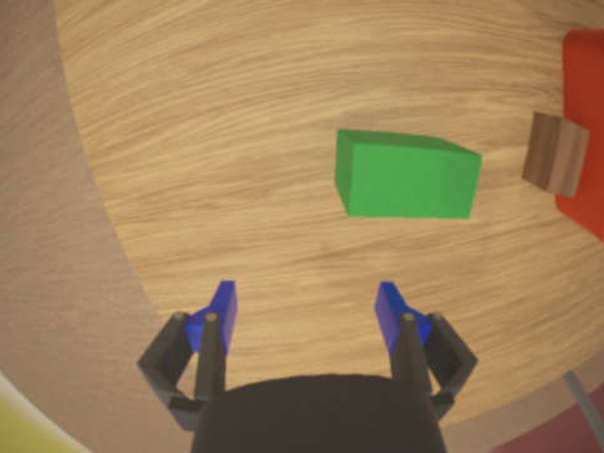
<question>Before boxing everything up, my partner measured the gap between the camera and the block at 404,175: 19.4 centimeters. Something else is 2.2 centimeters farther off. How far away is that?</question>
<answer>21.6 centimeters.</answer>
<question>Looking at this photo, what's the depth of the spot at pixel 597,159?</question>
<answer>19.9 centimeters.</answer>
